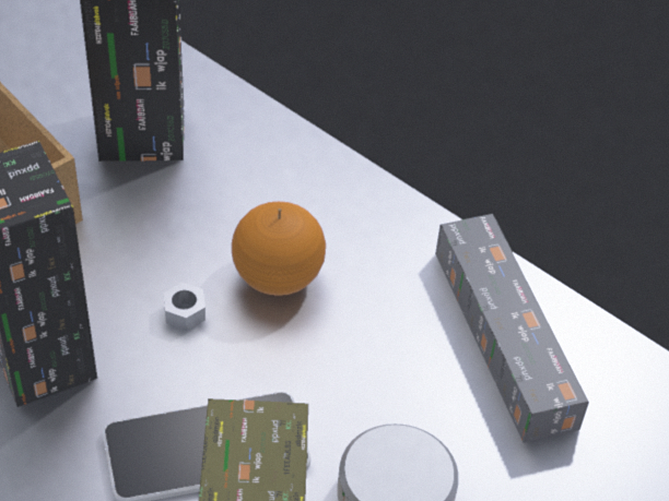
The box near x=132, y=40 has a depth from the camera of 1.103 metres.
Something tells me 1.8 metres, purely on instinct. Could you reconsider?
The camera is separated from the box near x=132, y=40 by 1.103 metres.
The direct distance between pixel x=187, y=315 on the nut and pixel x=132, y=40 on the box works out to 0.23 metres.
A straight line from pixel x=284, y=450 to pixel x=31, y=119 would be 0.444 metres long.
